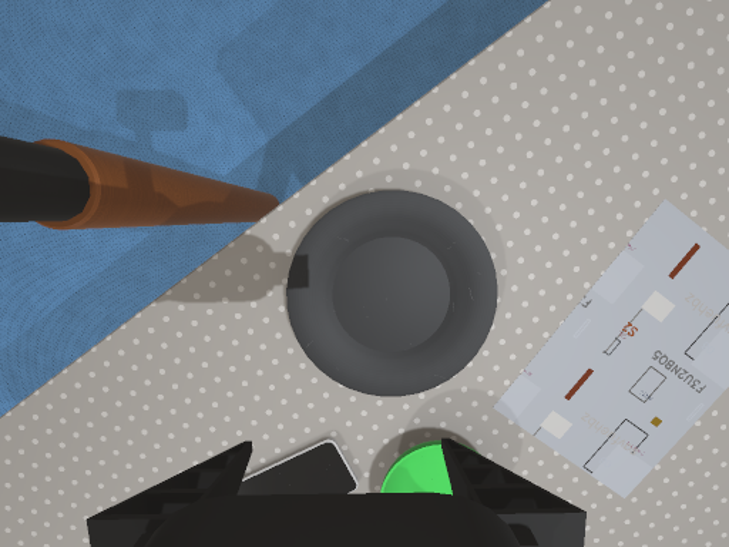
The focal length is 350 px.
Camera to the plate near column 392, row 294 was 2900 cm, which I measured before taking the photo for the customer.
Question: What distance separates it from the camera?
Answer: I think there's been a mix-up: it looks like 39.1 cm, not 2900 cm.

